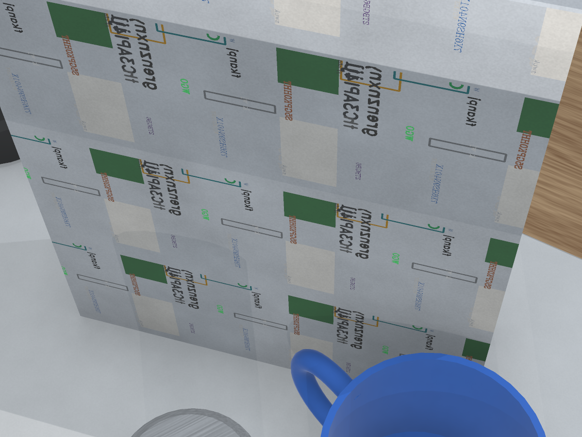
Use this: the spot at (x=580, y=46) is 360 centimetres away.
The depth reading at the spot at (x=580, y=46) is 360 centimetres.
